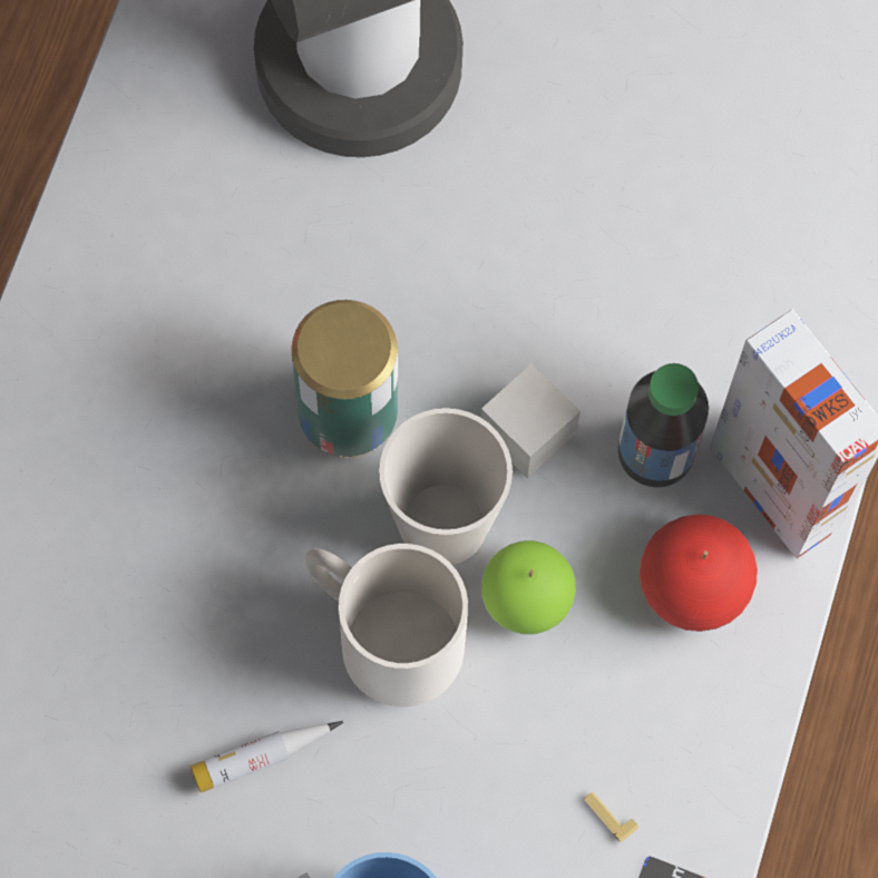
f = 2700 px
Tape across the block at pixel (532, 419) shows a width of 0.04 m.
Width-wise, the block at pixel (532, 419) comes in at 0.04 m.
